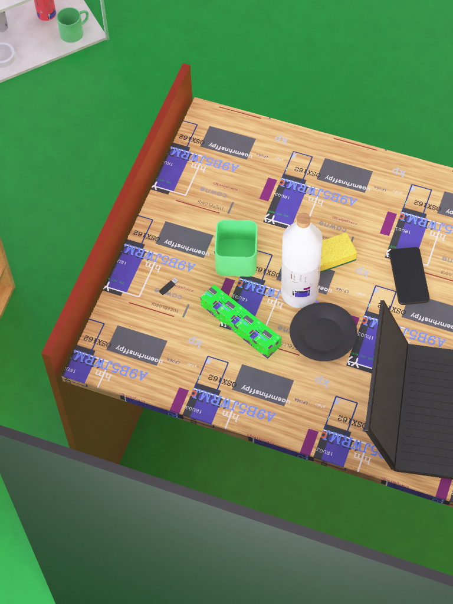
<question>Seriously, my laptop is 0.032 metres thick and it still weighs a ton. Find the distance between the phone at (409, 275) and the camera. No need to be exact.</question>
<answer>3.2 metres</answer>
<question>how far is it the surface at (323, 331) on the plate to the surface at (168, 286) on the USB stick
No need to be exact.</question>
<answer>0.4 metres</answer>
